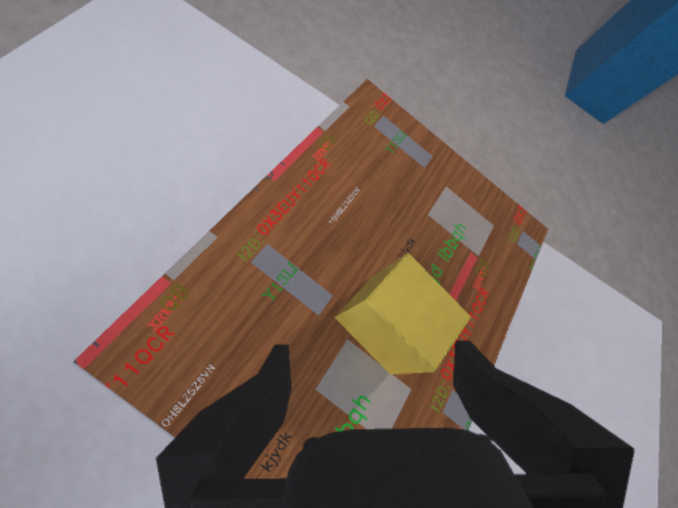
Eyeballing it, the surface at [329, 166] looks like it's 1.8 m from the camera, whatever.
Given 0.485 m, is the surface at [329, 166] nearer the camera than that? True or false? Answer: true
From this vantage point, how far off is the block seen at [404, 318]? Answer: 0.223 m
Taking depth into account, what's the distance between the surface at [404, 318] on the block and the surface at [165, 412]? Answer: 0.161 m
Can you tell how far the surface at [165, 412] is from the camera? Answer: 0.22 m
